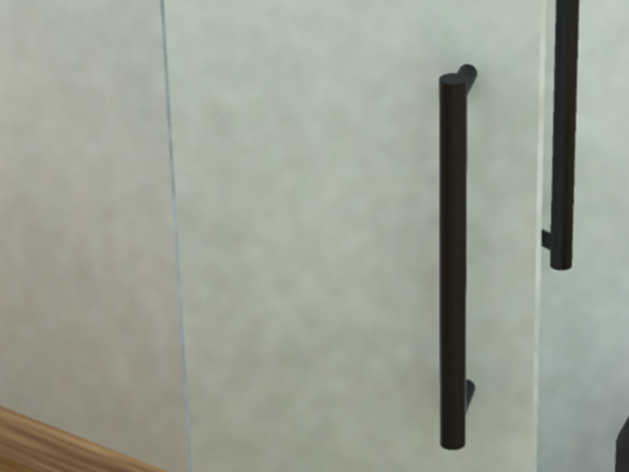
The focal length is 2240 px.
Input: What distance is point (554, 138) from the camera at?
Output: 105 cm
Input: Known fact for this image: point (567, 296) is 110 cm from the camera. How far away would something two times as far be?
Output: 220 cm
